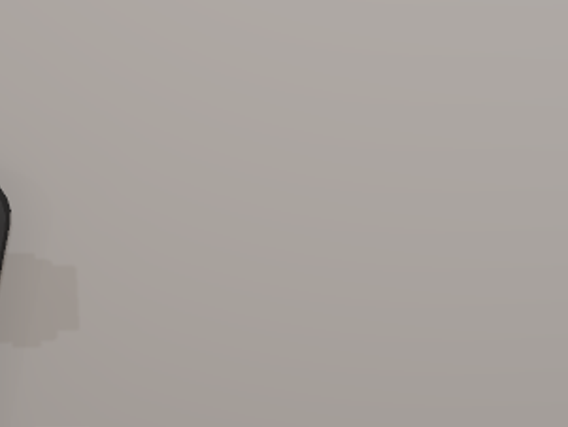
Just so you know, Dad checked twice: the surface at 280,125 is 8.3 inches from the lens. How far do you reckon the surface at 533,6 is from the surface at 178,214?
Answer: 4 inches.
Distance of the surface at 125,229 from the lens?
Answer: 8.5 inches.
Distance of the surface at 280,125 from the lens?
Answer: 8.3 inches.
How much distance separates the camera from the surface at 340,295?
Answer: 8.8 inches.
